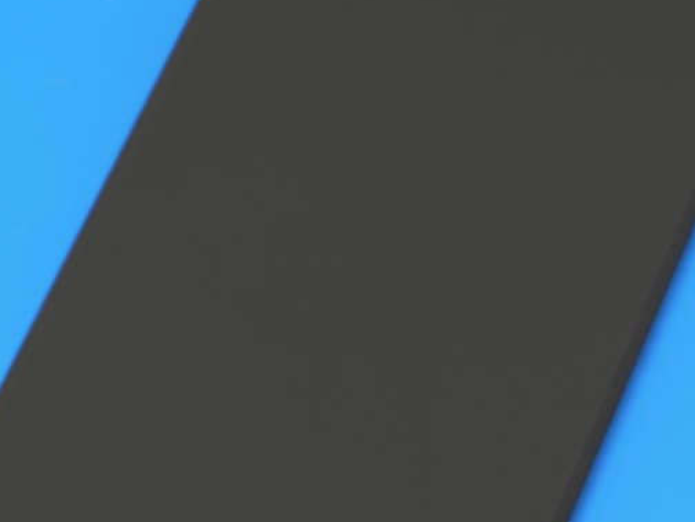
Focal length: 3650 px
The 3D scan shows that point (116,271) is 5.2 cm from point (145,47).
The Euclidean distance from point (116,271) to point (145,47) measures 5.2 cm.
